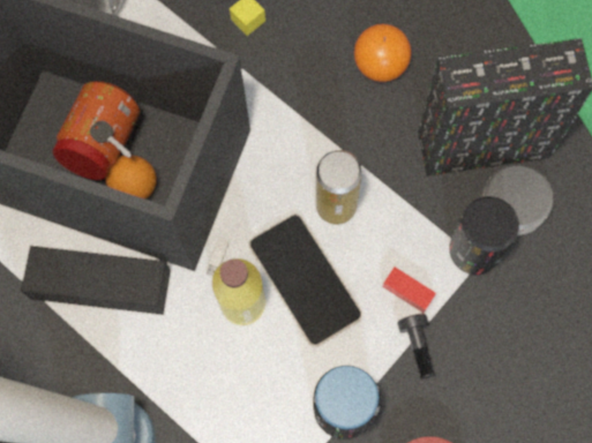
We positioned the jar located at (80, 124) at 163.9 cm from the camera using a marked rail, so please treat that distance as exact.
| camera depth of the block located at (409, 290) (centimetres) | 167.6 |
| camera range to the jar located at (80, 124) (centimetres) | 163.9 |
